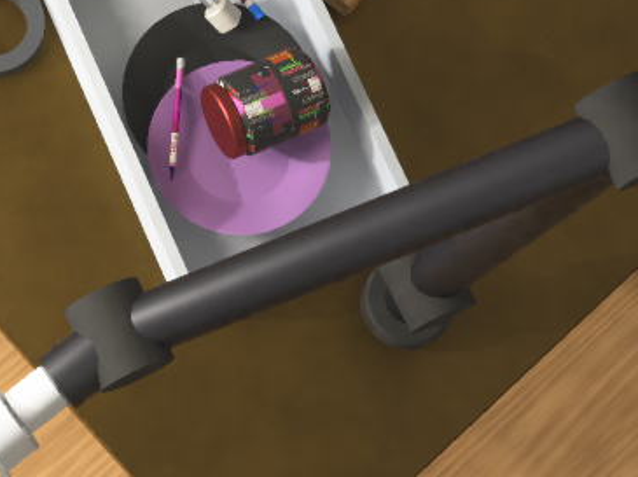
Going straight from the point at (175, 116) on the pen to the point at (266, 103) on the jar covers 0.12 metres.
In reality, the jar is 0.09 metres wide.
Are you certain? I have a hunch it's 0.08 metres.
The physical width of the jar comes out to 0.09 metres.
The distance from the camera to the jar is 2.36 metres.
